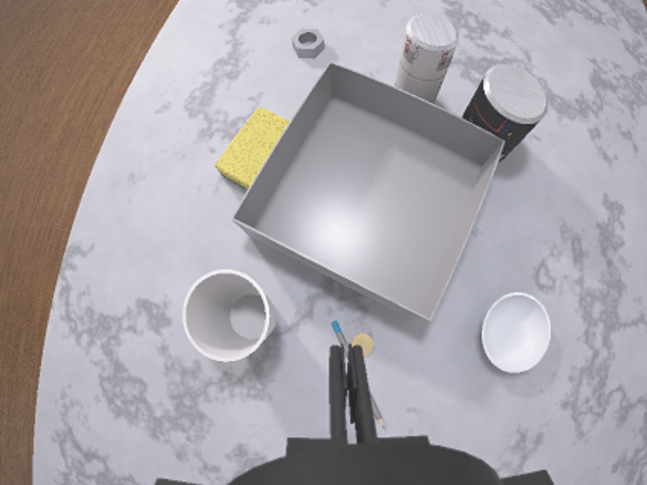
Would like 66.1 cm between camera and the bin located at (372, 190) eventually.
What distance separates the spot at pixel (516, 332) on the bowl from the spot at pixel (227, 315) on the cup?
approximately 32.2 cm
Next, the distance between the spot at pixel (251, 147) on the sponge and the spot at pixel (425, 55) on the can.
approximately 21.1 cm
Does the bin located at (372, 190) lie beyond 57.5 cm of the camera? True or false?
false
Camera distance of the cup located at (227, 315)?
approximately 38.2 cm
